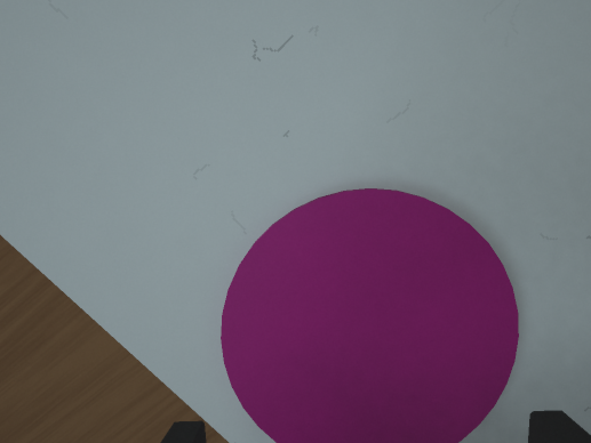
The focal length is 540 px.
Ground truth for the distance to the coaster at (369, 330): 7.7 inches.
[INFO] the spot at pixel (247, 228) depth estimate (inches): 7.7
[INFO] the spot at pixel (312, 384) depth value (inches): 7.9
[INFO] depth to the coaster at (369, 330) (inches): 7.7
